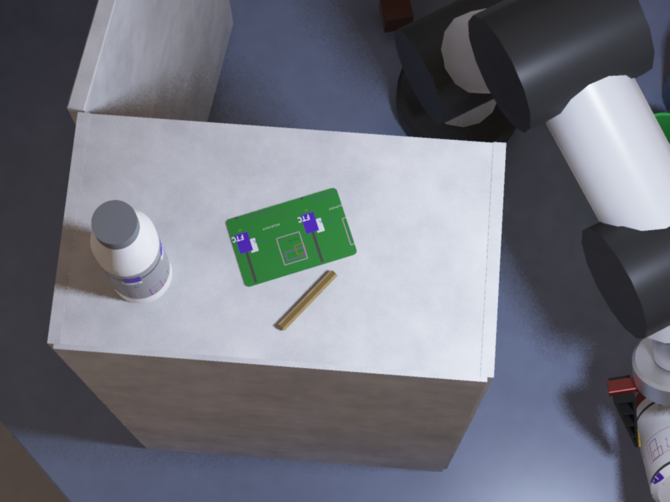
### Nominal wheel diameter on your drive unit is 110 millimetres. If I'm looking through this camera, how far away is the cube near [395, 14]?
About 1705 millimetres.

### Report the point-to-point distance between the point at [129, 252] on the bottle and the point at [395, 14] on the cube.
About 781 millimetres.

